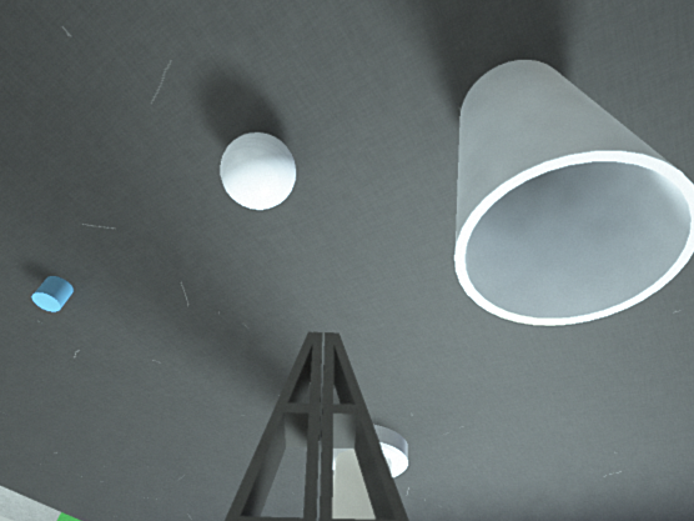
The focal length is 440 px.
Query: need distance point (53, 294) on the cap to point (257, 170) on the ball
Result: 0.223m.
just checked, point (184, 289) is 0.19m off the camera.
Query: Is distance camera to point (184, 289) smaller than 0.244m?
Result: Yes.
